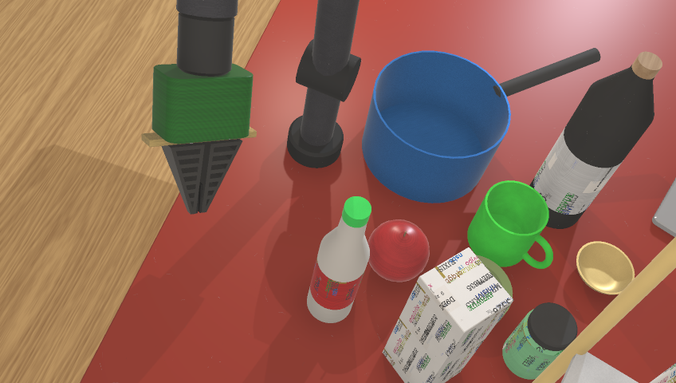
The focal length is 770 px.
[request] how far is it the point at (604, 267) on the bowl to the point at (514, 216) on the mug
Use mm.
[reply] ~147 millimetres
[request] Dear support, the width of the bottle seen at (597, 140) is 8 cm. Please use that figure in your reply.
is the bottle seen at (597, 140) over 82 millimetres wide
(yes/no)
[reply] No
